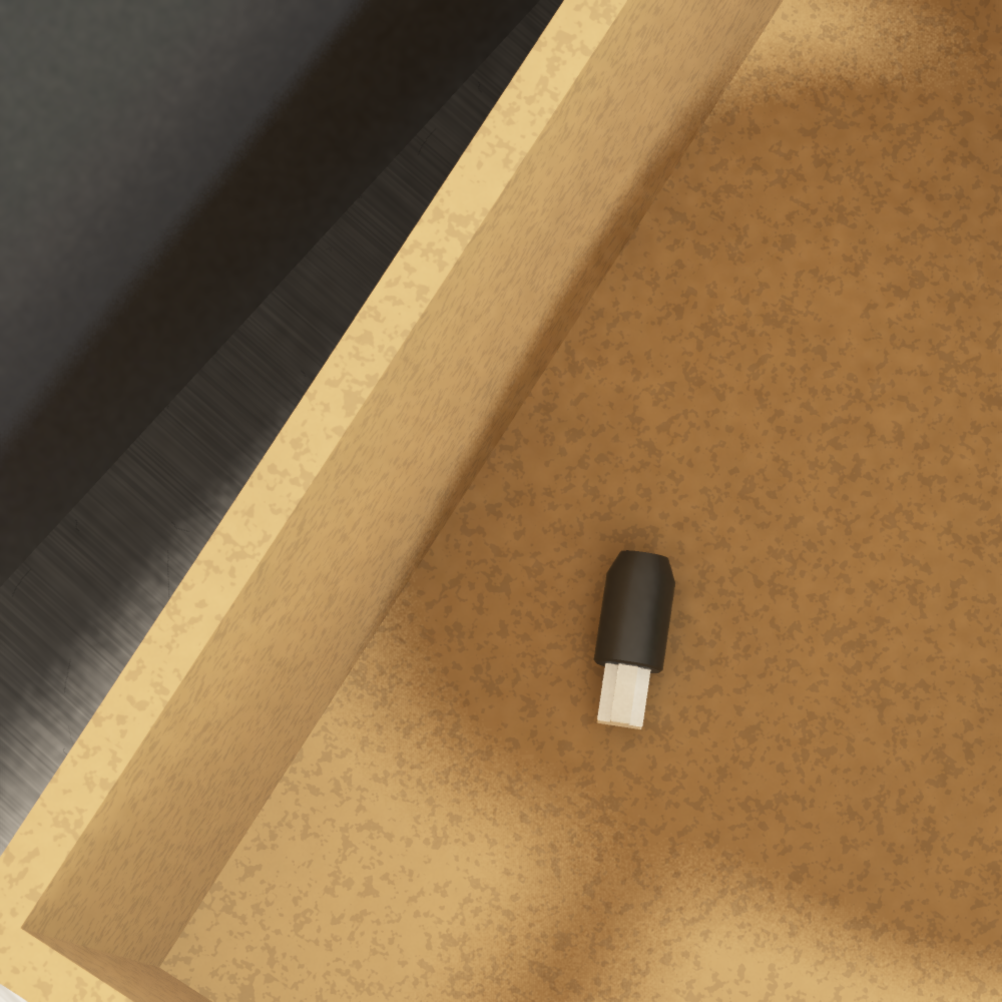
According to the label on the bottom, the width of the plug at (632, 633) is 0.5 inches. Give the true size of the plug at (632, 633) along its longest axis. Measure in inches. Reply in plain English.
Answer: The span of the plug at (632, 633) along its longest direction is 1.3 inches.
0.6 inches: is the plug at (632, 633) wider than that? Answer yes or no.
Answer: no
